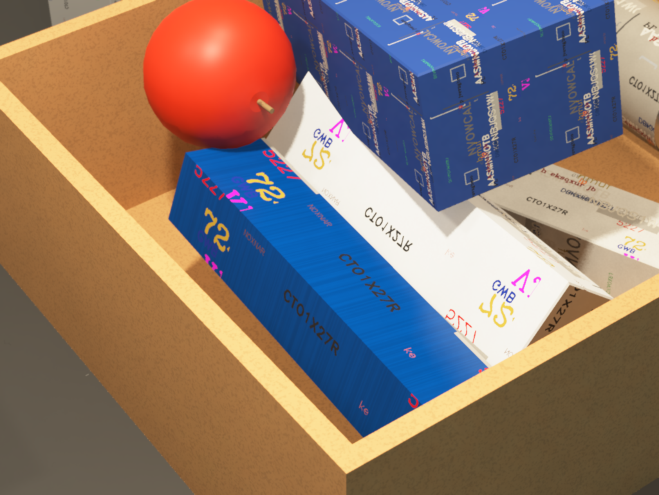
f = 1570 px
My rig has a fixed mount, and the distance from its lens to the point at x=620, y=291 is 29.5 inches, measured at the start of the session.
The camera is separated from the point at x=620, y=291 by 29.5 inches.
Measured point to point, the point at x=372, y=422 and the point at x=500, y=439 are 3 inches apart.
